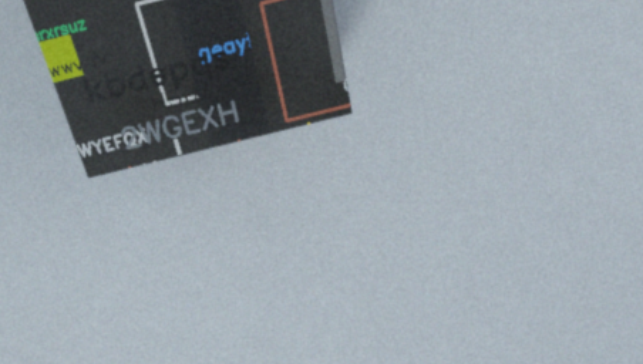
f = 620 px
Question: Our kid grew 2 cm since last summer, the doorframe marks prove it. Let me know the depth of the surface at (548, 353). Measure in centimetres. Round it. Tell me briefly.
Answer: It's 31 cm away.

